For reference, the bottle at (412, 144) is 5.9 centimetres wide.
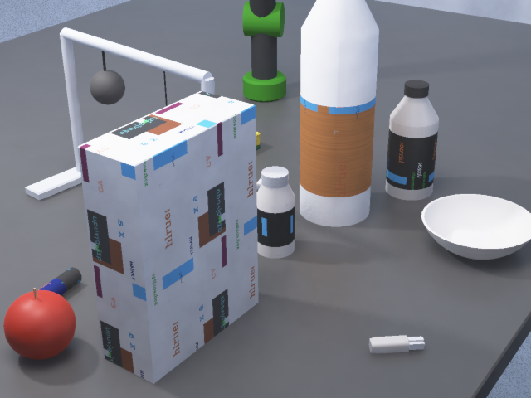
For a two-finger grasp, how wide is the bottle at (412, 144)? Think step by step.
Actual size = 5.9 cm (your figure)
No estimate is needed, so the answer is 5.9 cm.
